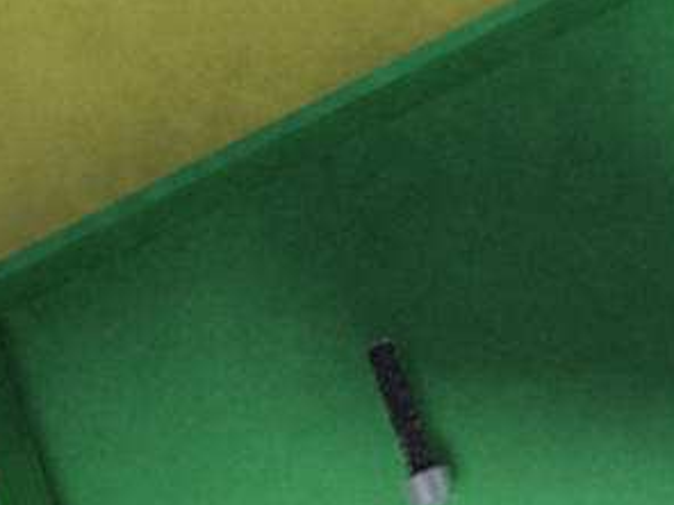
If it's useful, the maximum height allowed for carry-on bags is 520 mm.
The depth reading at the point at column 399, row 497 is 234 mm.
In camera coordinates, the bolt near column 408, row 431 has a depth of 228 mm.
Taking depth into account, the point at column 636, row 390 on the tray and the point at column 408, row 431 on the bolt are 57 mm apart.
